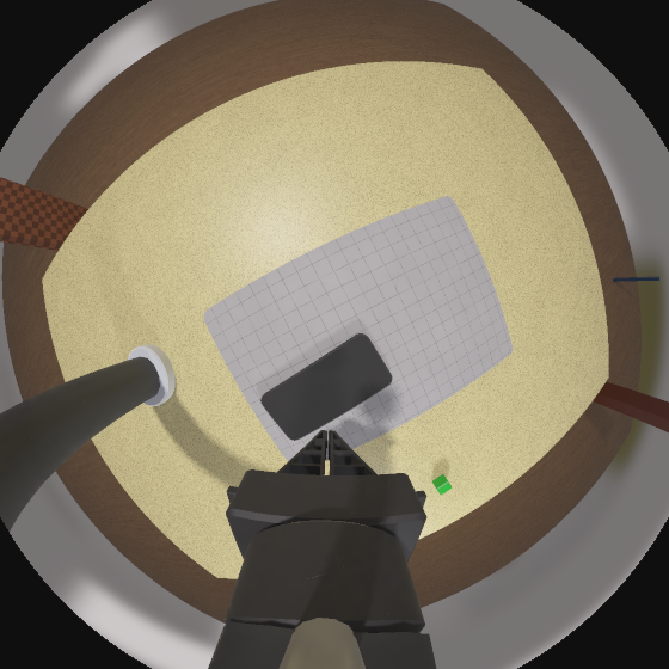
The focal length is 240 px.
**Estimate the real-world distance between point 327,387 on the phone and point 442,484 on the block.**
Around 249 mm, point to point.

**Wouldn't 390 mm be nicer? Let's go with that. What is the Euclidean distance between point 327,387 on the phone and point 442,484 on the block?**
About 249 mm.

